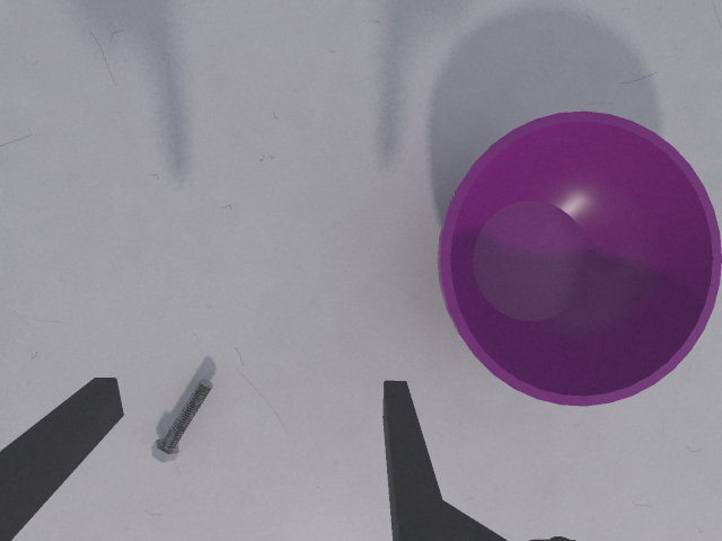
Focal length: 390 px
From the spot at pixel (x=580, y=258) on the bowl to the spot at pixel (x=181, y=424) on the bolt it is 155 mm.
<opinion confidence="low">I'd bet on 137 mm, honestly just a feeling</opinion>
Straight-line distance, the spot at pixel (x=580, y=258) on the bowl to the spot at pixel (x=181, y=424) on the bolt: 155 mm.
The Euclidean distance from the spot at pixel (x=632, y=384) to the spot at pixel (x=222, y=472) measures 138 mm.
